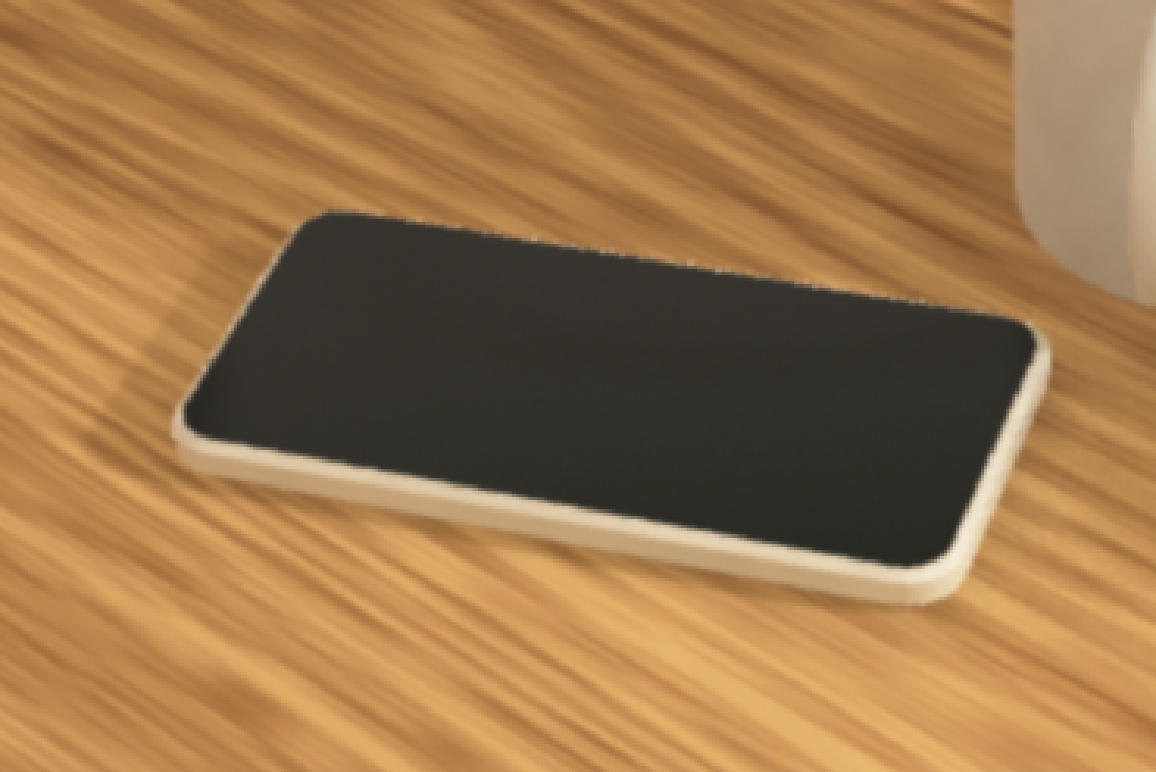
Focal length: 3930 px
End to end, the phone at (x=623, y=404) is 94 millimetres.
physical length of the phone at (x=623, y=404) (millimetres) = 94
